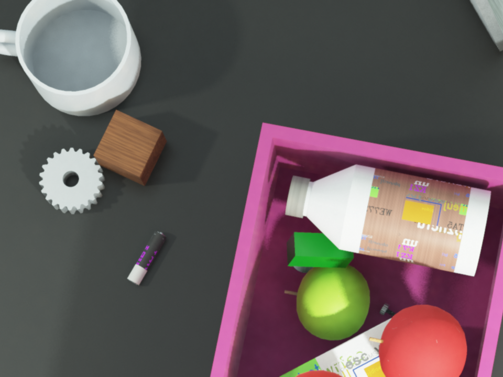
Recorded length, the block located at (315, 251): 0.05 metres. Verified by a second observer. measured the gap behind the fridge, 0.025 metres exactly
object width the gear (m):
0.05
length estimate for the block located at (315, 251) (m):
0.05
